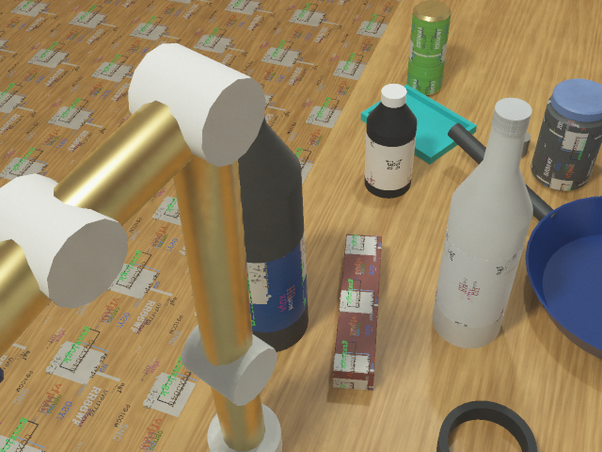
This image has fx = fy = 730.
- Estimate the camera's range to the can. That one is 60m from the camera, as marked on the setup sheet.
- About 1.042m, going by the photo. Is 60m a typo?
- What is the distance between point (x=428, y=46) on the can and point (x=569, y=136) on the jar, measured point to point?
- 0.254m.
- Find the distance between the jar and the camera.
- 0.893m.
